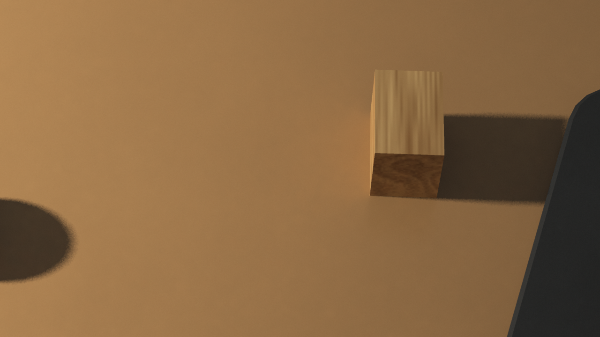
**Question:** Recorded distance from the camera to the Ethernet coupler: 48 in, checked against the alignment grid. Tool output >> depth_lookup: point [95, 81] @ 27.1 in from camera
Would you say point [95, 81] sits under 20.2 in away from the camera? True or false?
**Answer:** False

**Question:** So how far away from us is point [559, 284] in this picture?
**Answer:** 25.2 in

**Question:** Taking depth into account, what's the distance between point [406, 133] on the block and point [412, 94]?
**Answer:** 0.7 in

